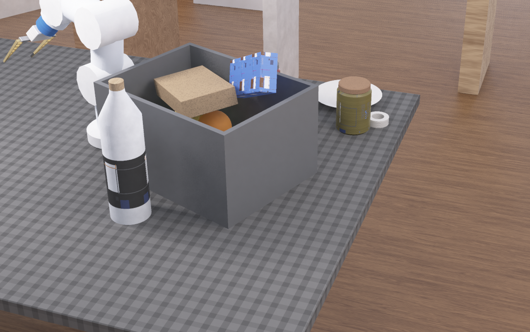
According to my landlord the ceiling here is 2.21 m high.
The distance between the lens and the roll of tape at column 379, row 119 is 2.16 m.
